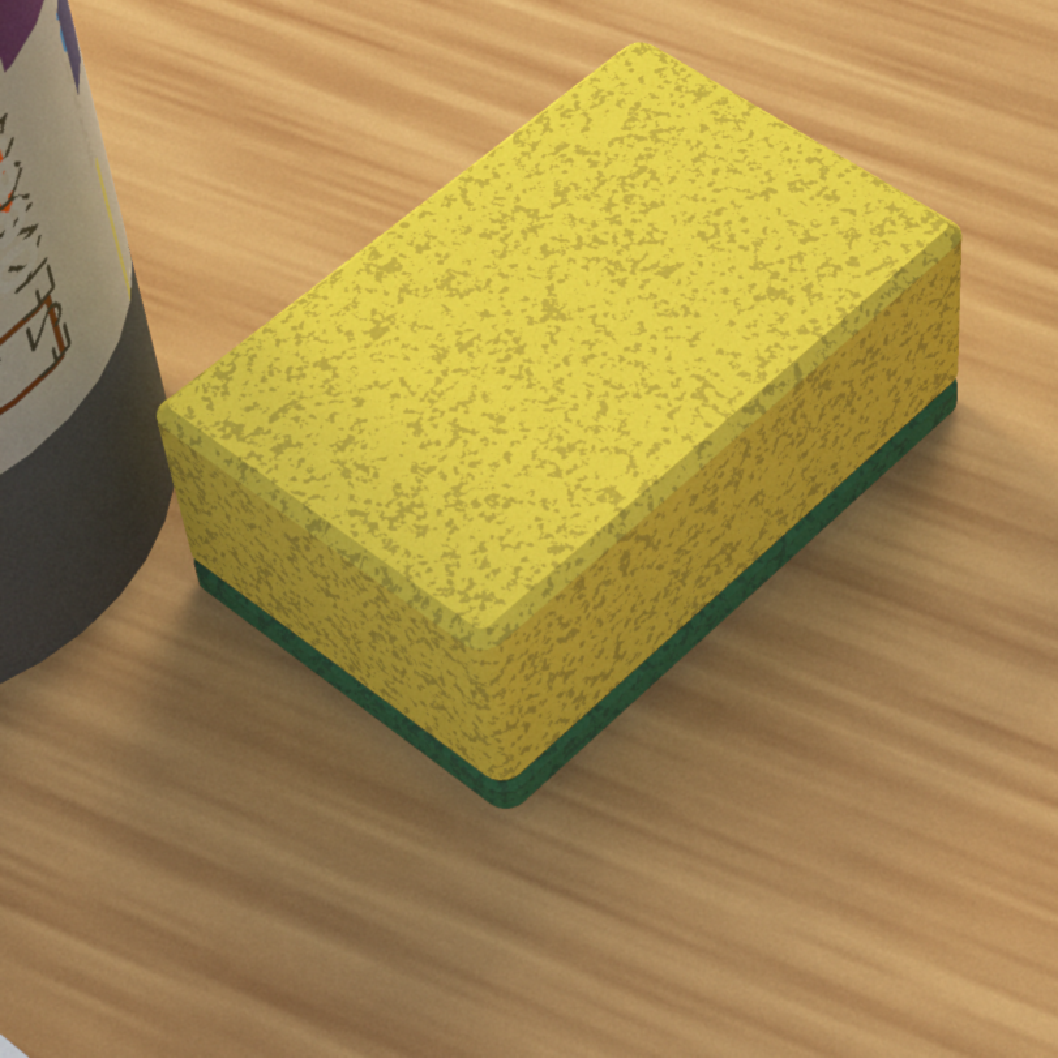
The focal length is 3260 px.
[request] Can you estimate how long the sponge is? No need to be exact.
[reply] 11 centimetres.
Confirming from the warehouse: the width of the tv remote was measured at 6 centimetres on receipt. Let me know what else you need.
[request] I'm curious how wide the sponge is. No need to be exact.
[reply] 7 centimetres.
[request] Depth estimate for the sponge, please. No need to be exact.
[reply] 45 centimetres.
